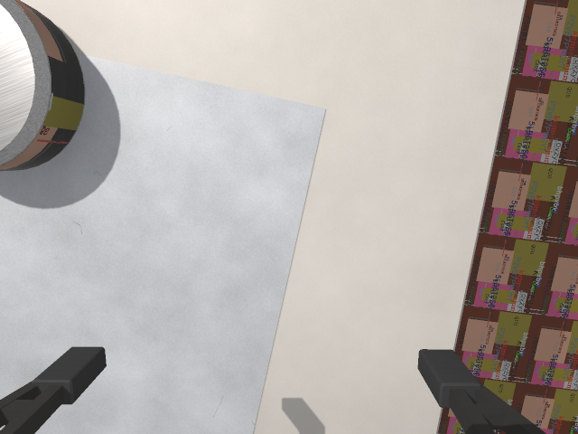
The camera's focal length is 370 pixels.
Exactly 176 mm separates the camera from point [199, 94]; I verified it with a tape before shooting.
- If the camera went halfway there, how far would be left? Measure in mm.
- 88 mm
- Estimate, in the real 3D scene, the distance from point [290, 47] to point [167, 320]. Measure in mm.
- 150 mm
